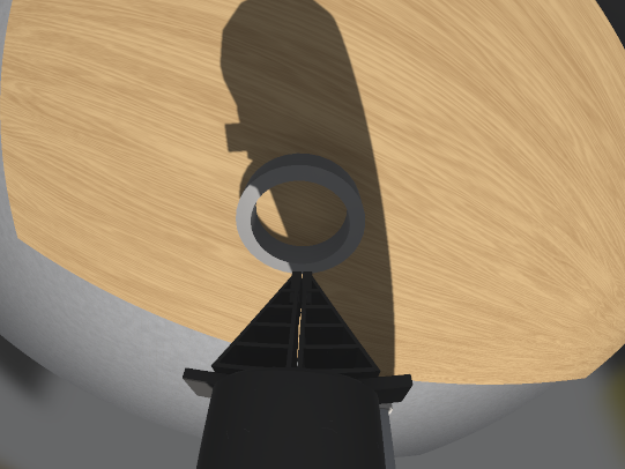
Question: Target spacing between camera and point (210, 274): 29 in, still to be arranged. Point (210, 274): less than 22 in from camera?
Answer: yes

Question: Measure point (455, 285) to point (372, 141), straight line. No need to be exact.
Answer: about 8 in

